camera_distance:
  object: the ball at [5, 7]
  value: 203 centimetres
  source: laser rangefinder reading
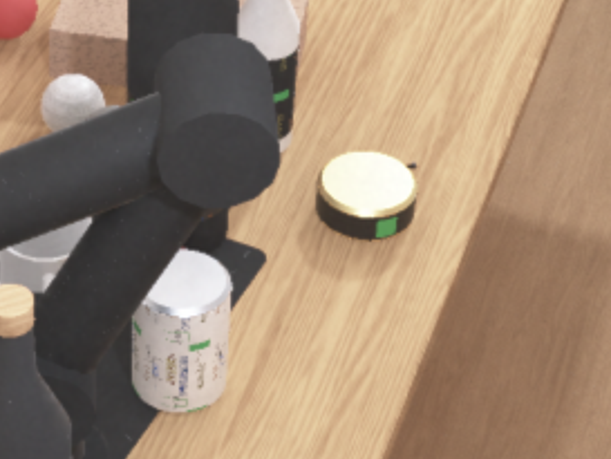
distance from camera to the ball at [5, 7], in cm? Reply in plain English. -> The distance between the lens and the ball at [5, 7] is 203 centimetres.
